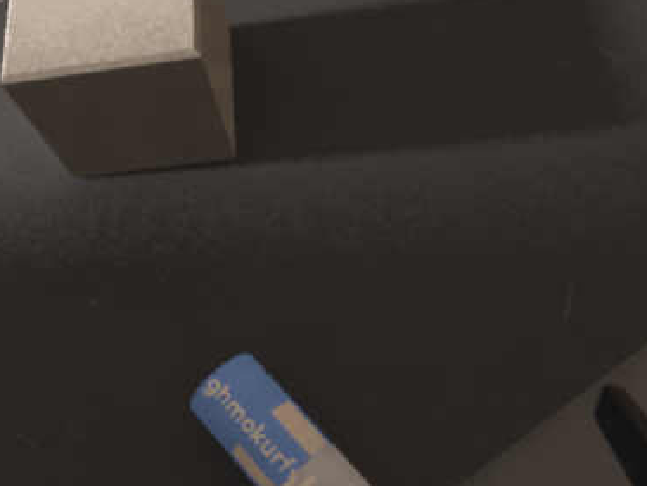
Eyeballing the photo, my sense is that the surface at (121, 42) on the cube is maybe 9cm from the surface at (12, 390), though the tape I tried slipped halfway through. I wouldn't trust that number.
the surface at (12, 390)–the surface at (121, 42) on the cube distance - 10cm
